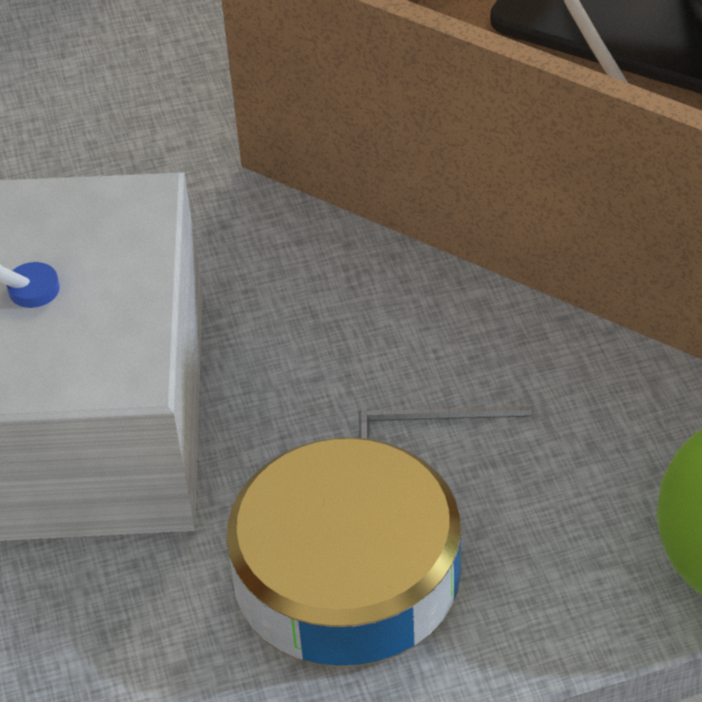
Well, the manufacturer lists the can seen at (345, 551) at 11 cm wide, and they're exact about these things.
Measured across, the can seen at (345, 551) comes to 11 cm.
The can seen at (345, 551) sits 92 cm from the camera.
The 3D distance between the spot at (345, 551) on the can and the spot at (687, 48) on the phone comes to 45 cm.
